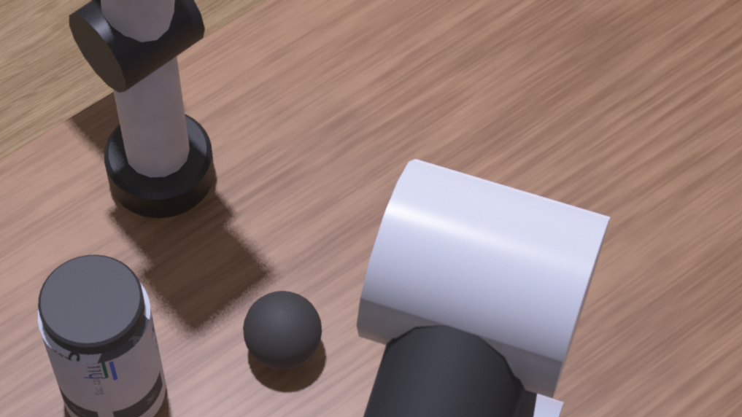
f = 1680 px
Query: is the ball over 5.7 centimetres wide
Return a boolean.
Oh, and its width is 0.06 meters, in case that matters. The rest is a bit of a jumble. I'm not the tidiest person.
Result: True.
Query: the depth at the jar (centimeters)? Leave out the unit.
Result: 116.6
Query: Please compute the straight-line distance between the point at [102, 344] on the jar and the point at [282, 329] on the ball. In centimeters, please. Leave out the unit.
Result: 16.5
